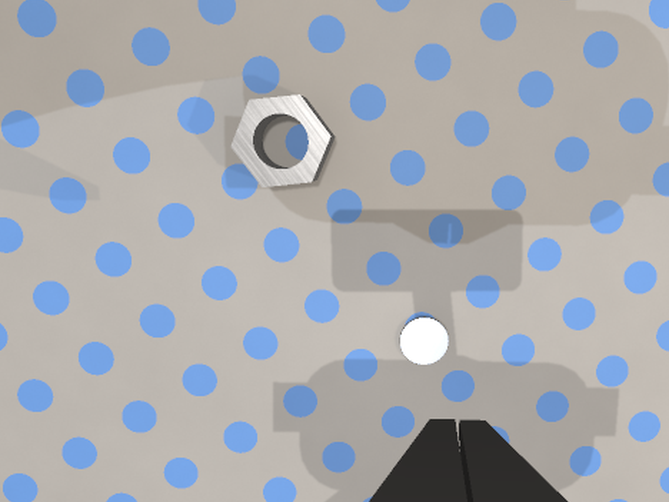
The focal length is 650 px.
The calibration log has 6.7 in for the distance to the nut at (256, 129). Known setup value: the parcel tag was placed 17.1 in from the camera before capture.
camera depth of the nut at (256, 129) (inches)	6.7
